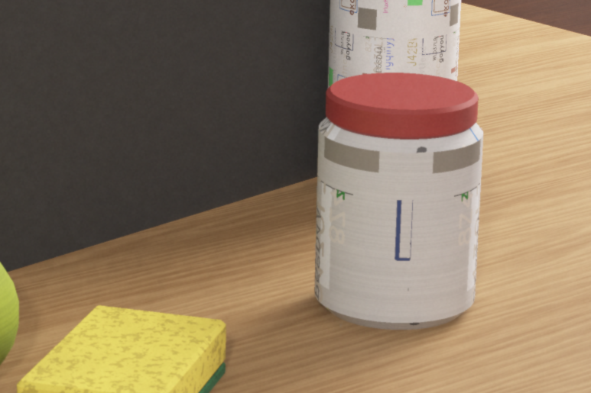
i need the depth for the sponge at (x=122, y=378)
91.5 cm

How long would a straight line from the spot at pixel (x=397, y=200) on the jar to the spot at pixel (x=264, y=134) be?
23.6 cm

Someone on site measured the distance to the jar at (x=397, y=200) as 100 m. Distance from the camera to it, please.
Roughly 102.4 cm. The 100 m figure must have the wrong number or unit.

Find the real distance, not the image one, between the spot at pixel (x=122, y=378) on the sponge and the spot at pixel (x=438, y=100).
22.4 cm

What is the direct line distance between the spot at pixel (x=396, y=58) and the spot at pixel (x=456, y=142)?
19.3 cm

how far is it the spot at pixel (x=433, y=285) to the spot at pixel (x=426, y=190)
5 cm

